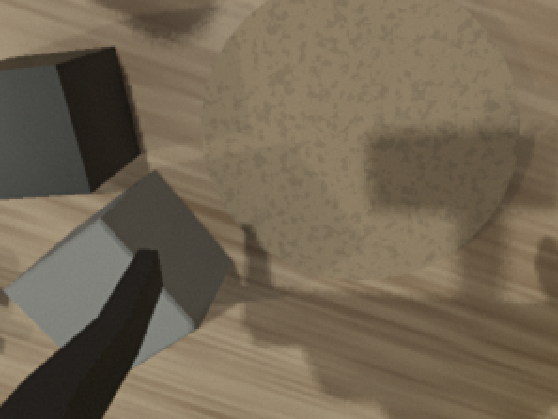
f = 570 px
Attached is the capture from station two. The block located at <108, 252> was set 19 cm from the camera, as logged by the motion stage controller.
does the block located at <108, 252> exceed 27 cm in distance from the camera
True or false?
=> False.
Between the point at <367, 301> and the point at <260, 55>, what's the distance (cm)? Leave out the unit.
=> 10.9
